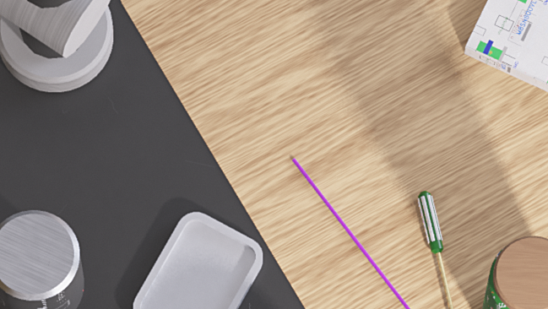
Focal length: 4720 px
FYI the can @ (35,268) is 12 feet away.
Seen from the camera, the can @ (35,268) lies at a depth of 12 feet.
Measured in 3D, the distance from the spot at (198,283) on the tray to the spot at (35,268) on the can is 0.5 feet.
